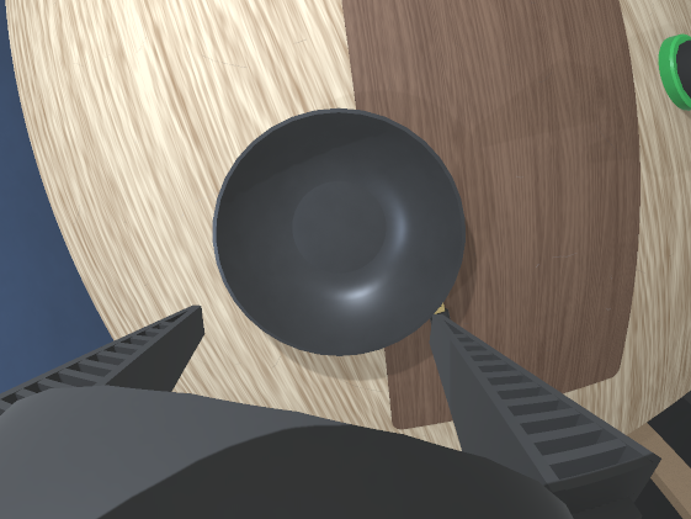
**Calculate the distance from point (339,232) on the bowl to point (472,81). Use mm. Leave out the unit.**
173

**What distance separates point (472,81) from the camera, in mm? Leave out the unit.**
279

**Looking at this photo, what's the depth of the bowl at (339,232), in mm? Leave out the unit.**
311

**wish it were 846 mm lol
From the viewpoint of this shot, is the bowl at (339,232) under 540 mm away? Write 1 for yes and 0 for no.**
1

